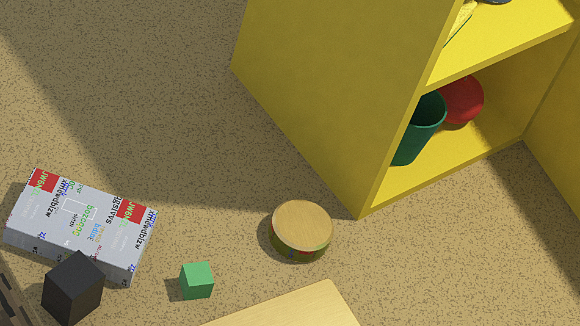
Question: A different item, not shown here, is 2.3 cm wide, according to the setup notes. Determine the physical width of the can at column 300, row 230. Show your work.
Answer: Depth ≈ 170.7 cm
Opposite edges: (271, 218), (329, 243)
Size in pixels = sqrt((329 - 271)^2 + (243 - 218)^2) = 63 px
Focal length ≈ 1280 px
True size = depth * size in pixels / focal length = 170.7 * 63 / 1280 = 8.4 cm
